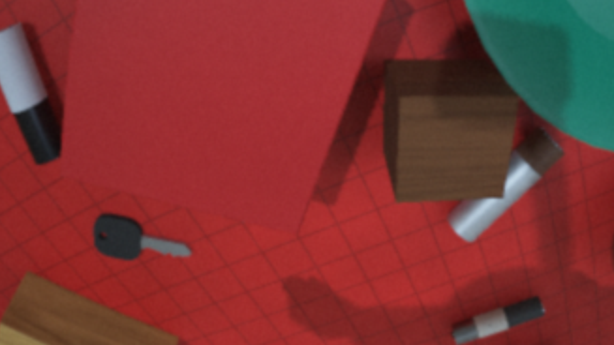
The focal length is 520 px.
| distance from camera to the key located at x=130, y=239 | 20 cm |
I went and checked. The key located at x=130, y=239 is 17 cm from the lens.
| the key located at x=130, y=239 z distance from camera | 17 cm |
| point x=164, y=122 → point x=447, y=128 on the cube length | 7 cm |
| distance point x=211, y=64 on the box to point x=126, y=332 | 12 cm |
